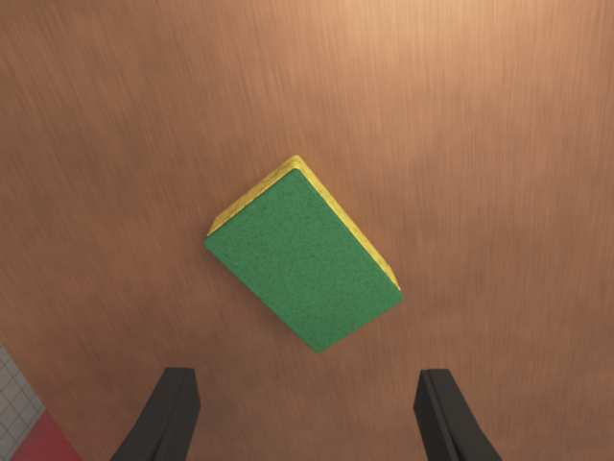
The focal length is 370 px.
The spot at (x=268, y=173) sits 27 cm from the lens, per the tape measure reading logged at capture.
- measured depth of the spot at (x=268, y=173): 27 cm
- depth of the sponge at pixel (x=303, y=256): 25 cm
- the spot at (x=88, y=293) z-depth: 30.9 cm
